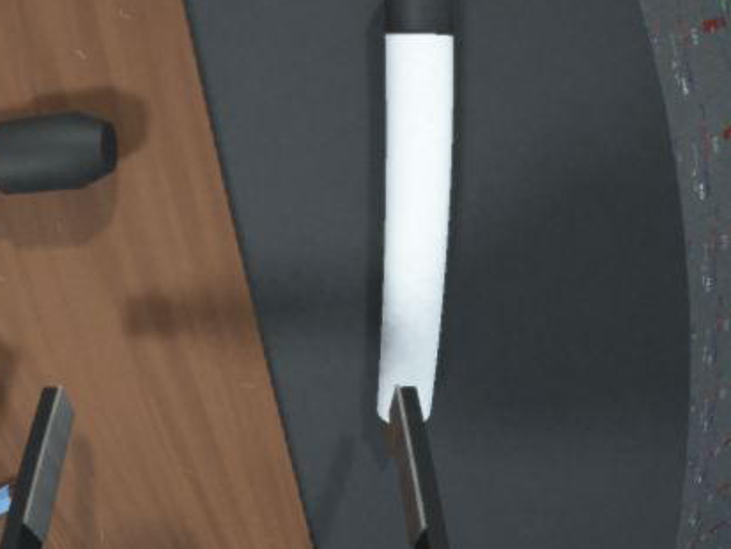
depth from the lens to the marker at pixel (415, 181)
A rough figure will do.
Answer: 11 centimeters
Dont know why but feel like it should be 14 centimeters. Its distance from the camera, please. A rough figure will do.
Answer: 11 centimeters
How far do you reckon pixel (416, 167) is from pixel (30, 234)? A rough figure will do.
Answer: 9 centimeters
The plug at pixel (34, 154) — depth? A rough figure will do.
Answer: 9 centimeters
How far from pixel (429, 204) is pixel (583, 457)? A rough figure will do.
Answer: 11 centimeters
